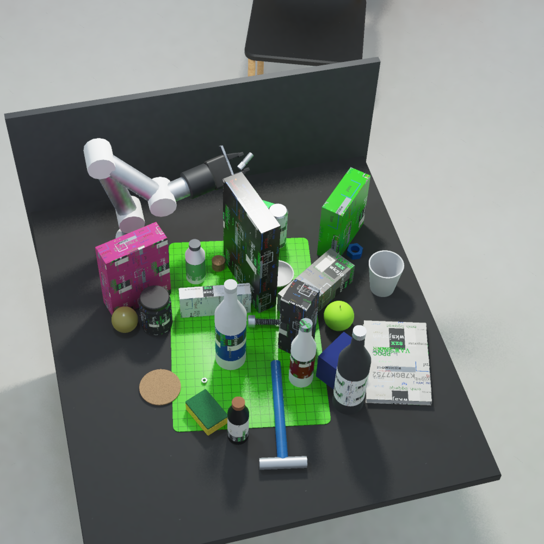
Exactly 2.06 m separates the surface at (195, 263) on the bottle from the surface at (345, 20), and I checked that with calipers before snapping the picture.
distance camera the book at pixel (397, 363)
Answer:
3.18 m
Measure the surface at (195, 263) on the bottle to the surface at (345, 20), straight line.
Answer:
2.06 m
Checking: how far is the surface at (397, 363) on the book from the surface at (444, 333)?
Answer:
1.37 m
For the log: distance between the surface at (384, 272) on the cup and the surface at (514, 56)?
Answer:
2.69 m
